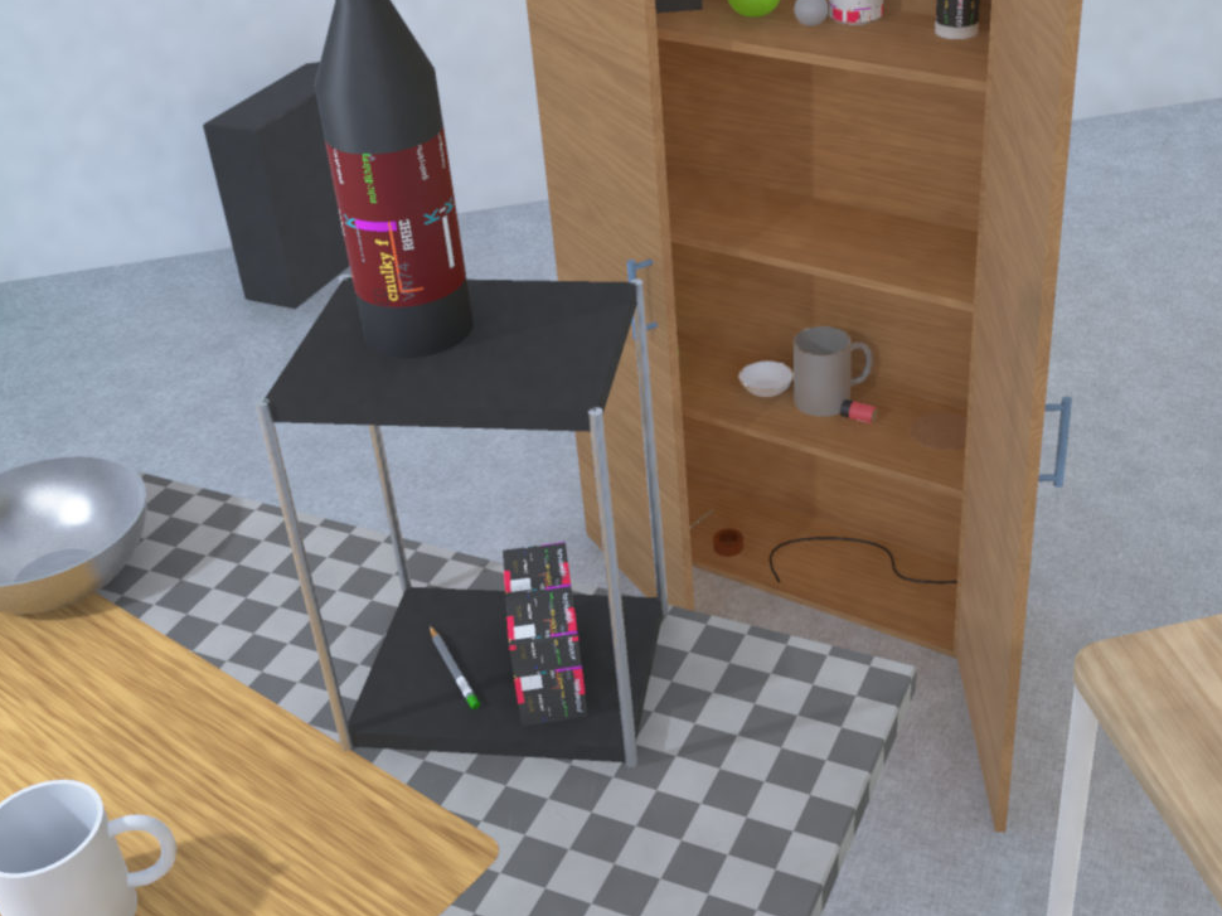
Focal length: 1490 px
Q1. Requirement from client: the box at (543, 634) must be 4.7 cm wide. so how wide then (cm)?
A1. 4.9 cm

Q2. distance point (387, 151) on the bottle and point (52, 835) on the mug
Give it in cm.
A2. 53.1 cm

